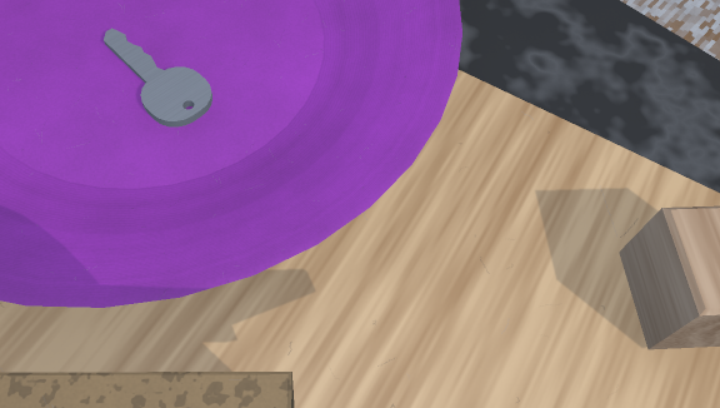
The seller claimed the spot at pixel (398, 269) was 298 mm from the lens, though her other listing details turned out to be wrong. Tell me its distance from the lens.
That's 210 mm.
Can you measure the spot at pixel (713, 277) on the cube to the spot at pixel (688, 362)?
They're about 36 mm apart.
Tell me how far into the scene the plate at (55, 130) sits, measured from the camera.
Depth: 222 mm.
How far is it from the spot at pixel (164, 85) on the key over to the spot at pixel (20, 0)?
~75 mm
